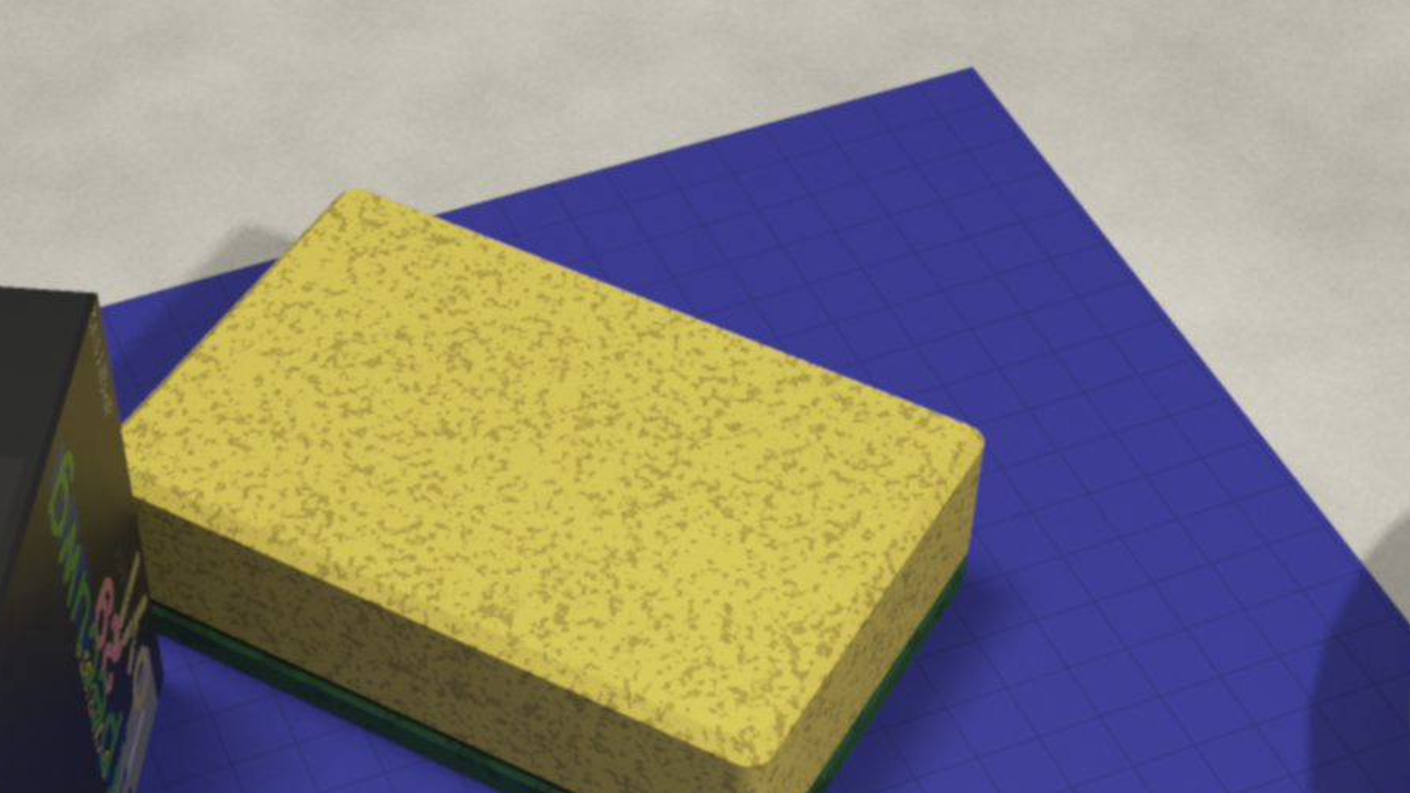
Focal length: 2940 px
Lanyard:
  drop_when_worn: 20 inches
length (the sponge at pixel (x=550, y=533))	4 inches
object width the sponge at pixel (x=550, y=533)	3 inches
